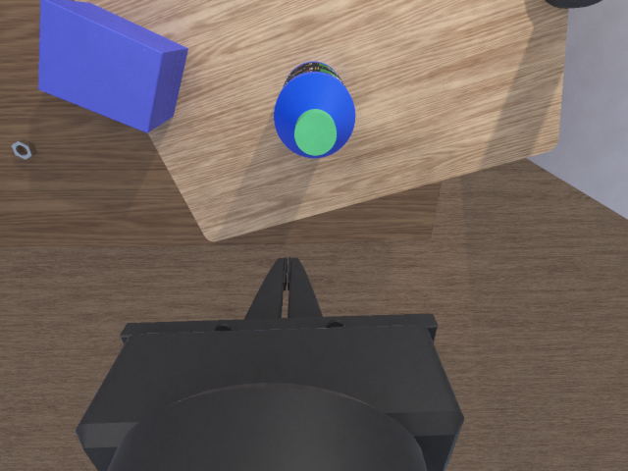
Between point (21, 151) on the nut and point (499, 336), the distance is 80.6 inches.
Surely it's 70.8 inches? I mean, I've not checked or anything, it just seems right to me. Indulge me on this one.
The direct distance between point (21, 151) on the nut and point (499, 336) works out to 80.6 inches.
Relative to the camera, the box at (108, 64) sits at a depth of 11.7 inches.
